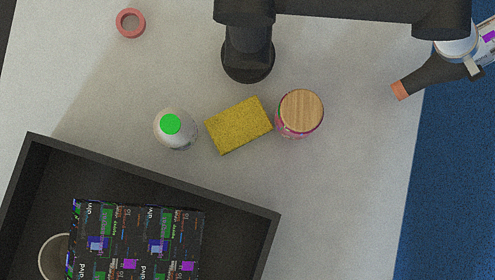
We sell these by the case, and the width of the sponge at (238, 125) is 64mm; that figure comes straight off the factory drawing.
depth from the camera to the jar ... 1023mm
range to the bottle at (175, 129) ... 1010mm
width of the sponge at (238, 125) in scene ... 64mm
